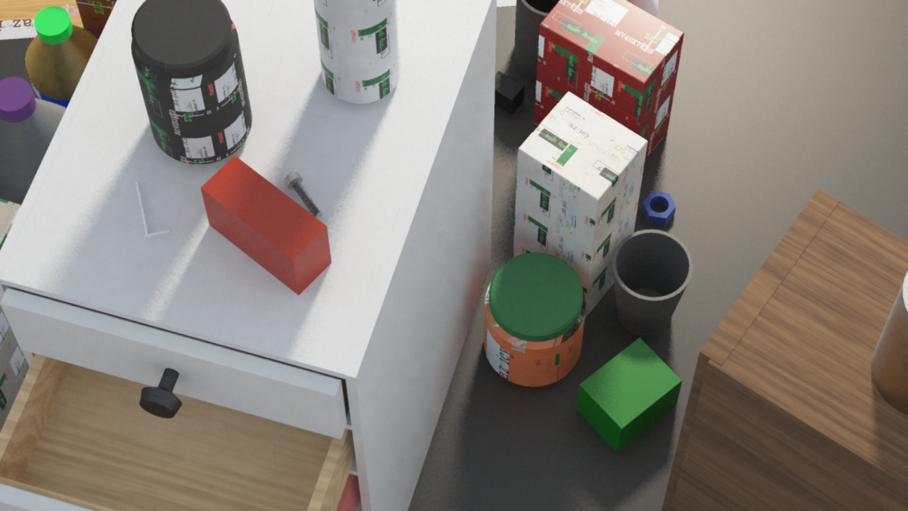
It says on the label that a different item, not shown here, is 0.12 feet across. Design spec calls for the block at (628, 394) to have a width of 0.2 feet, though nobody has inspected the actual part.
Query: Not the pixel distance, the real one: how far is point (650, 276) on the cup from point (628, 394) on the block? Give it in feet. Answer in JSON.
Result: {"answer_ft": 0.4}
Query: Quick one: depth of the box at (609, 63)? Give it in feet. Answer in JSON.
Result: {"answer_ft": 5.5}
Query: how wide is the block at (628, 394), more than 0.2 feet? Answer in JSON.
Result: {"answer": true}
